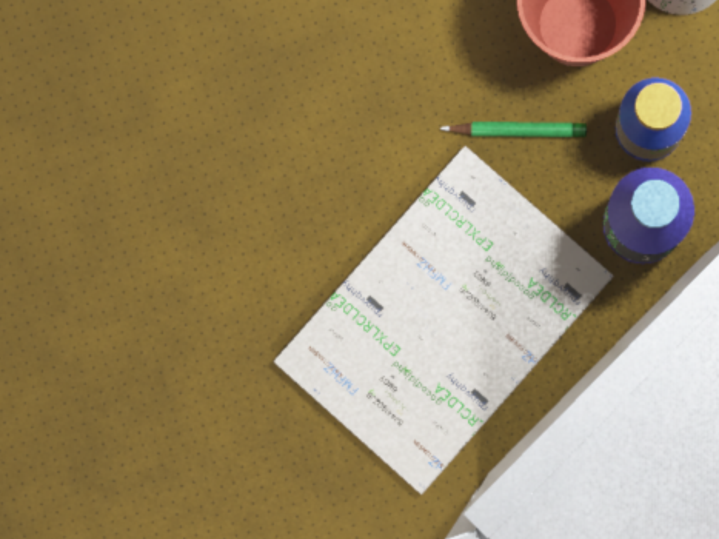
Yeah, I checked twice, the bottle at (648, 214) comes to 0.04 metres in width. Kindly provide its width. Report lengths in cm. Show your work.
True size ≈ 4.0 cm (given)
No estimate is needed, so the answer is 4.0 cm.
